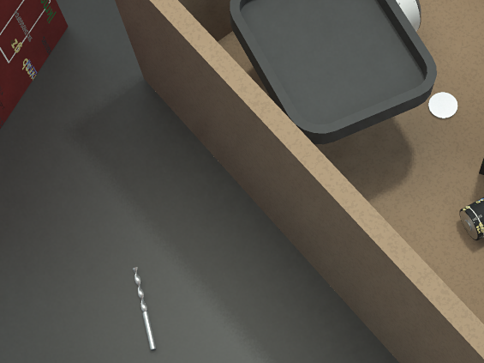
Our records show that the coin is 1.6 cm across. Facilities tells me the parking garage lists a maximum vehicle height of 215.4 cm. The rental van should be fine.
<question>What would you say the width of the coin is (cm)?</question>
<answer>1.6 cm</answer>
